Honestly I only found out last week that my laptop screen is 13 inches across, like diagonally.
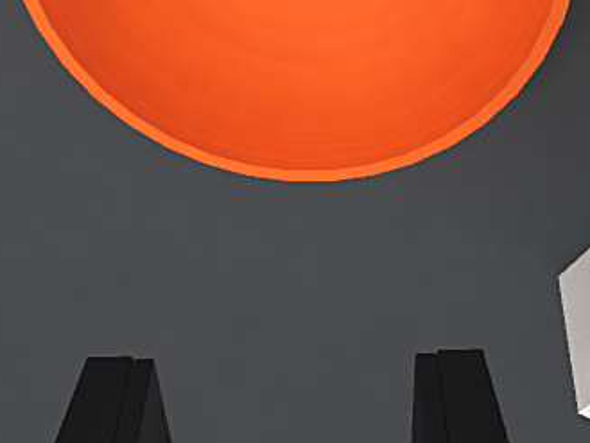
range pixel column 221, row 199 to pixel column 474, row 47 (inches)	4
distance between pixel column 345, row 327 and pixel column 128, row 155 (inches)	3
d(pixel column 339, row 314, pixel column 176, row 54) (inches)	4
